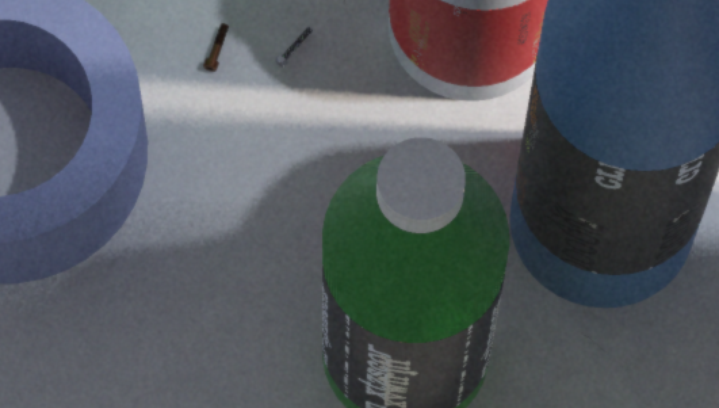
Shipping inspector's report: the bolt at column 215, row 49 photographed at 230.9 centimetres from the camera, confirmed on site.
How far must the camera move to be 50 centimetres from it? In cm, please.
It works out to 180.9 centimetres.

